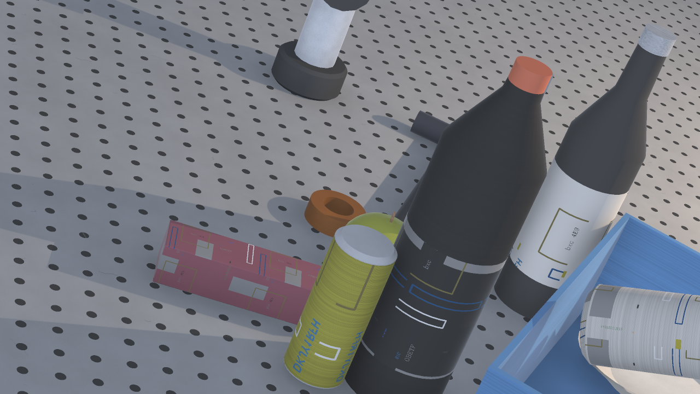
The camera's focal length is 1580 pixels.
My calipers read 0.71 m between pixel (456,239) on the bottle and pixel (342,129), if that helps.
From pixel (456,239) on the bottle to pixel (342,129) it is 0.71 m.
